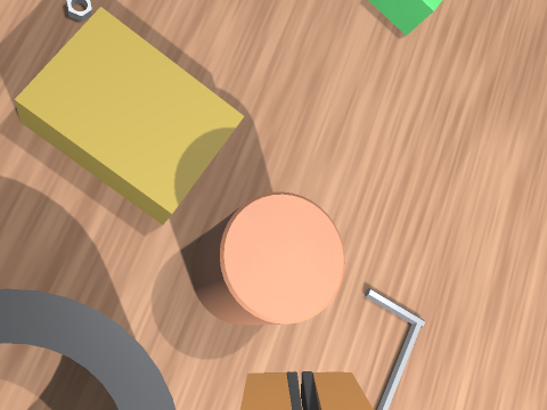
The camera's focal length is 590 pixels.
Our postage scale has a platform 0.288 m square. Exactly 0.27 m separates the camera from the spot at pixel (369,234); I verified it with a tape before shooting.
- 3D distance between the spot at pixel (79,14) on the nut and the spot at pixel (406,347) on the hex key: 0.2 m
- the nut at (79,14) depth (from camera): 0.243 m
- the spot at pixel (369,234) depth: 0.27 m
